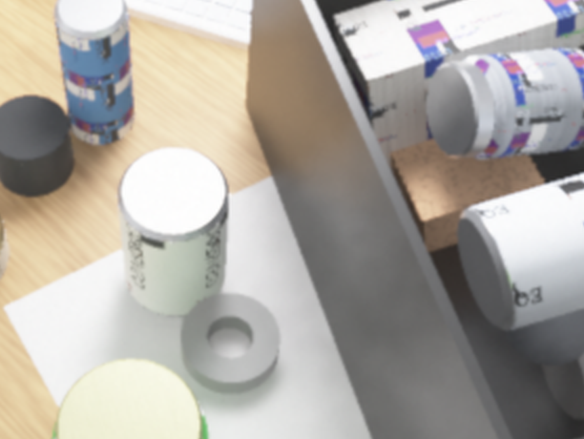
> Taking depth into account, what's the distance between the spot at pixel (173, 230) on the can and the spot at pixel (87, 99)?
approx 167 mm
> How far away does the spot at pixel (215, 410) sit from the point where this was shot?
That's 804 mm.
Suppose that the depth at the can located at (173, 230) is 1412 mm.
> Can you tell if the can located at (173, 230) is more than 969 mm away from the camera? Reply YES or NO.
YES
